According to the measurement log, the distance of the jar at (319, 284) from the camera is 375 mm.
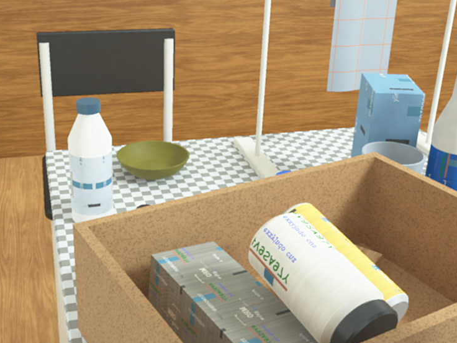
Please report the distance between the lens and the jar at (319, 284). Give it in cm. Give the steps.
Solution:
Depth = 37.5 cm (from the question)
So the depth is 37.5 cm.
